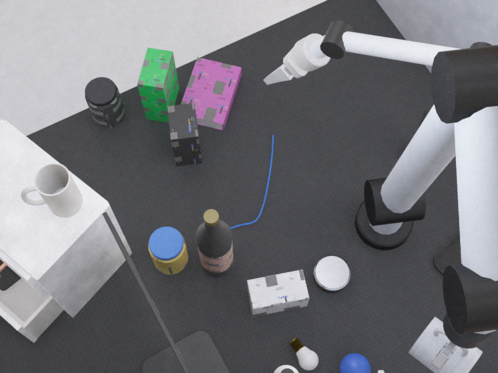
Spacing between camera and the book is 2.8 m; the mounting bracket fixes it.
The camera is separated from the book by 2.8 m.
